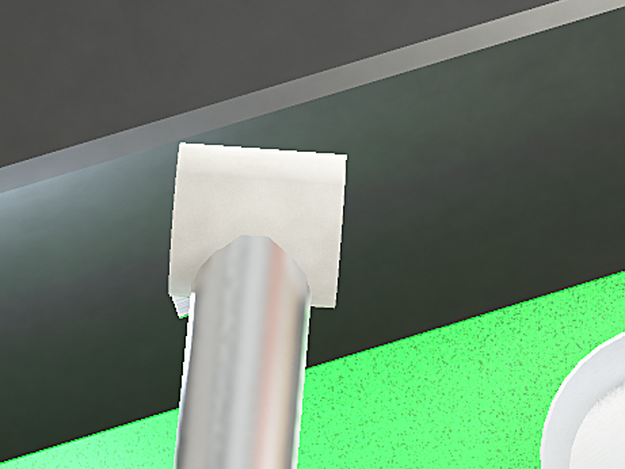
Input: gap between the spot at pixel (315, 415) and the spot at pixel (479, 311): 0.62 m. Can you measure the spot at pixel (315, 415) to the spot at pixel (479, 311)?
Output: 0.62 m.
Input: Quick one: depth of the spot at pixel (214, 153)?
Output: 3.27 m.
